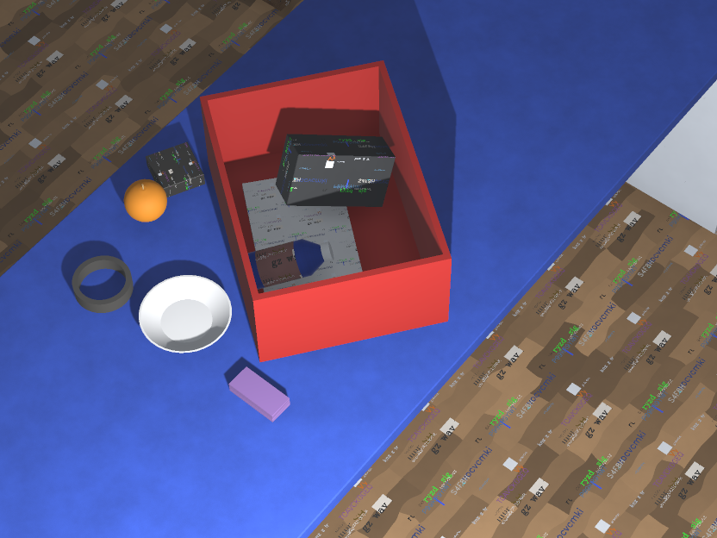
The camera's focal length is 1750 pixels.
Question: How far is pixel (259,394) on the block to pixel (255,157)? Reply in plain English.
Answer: 0.47 m

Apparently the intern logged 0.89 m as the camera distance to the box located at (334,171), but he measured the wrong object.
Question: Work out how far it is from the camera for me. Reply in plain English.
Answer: 2.75 m, roughly.

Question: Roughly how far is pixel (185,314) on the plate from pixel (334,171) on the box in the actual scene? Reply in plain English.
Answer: Straight line: 0.32 m.

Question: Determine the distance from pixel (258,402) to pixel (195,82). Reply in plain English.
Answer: roughly 1.39 m

